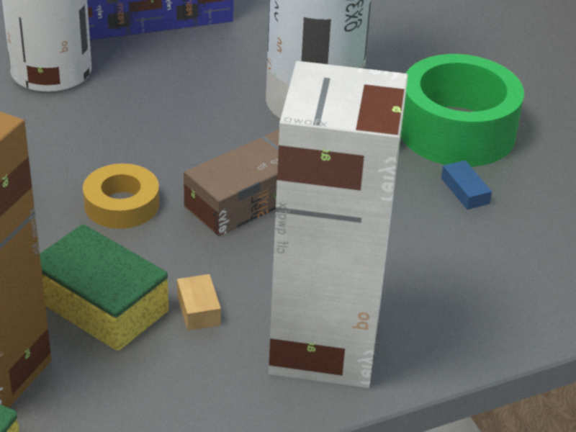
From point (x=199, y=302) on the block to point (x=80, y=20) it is 33 cm.
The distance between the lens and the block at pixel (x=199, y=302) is 93 cm.
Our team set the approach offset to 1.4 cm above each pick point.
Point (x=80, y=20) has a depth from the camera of 112.7 cm.
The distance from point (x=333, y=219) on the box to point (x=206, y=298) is 16.8 cm.
